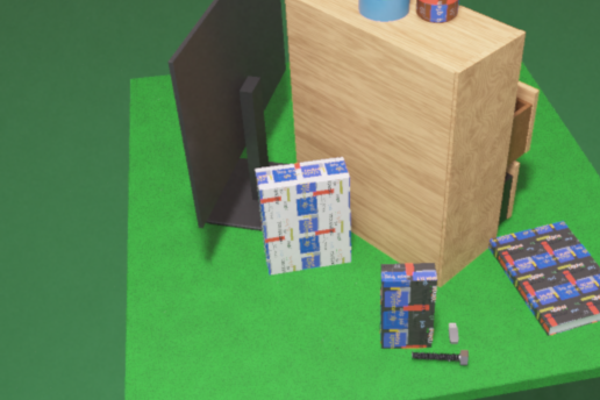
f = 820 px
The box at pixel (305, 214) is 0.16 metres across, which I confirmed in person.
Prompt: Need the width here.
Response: 0.16 metres

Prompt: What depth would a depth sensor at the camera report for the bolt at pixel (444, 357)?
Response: 1.39 metres

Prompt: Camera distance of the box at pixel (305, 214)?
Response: 1.47 metres

